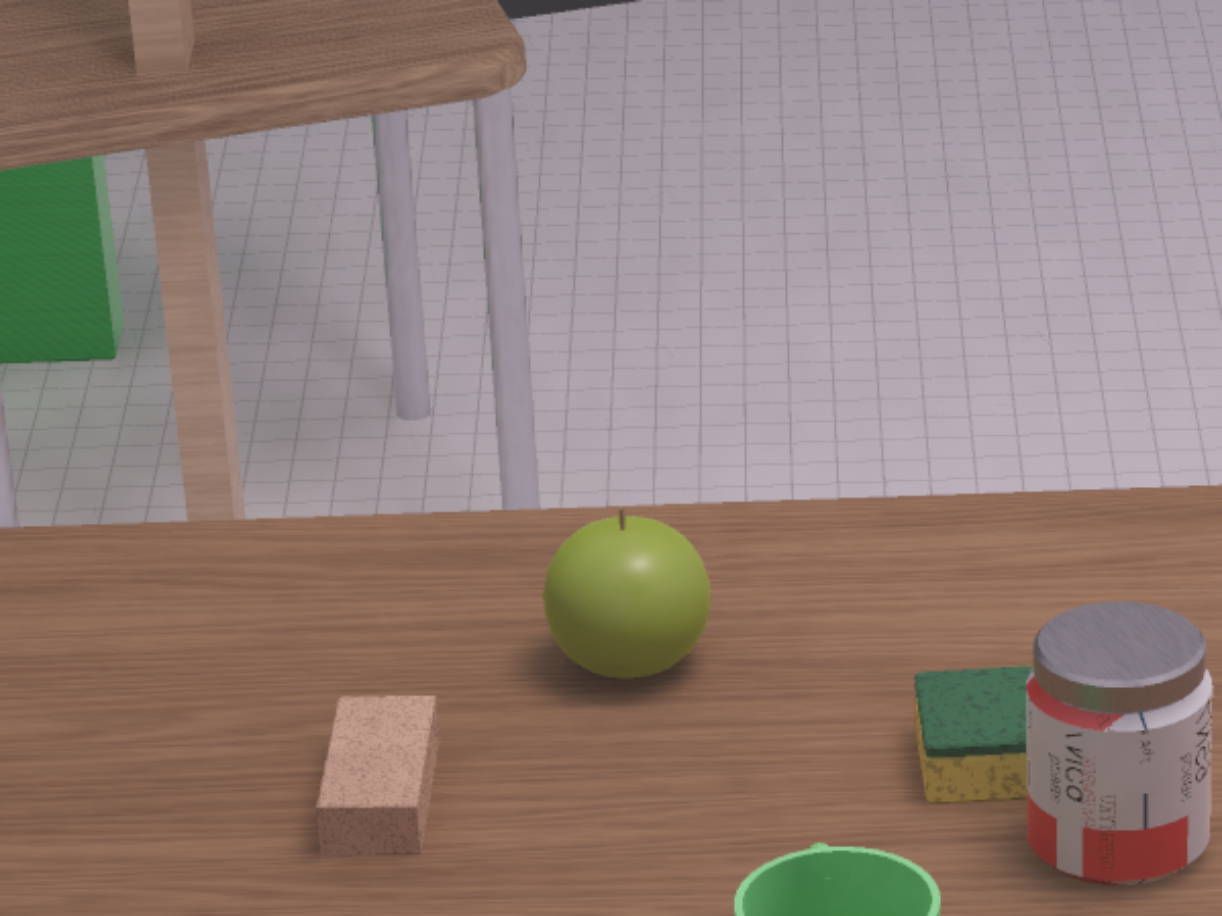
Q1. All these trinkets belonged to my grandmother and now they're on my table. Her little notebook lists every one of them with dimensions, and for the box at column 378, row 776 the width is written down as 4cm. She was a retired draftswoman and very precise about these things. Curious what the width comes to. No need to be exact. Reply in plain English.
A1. The box at column 378, row 776 has a width of 4cm.

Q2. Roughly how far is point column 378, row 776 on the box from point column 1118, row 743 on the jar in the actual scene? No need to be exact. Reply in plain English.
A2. From point column 378, row 776 on the box to point column 1118, row 743 on the jar it is 28cm.

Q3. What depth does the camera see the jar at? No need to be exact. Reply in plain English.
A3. The camera is separated from the jar by 167cm.

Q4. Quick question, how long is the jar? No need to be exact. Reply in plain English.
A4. The longest visible dimension of the jar is 10cm.

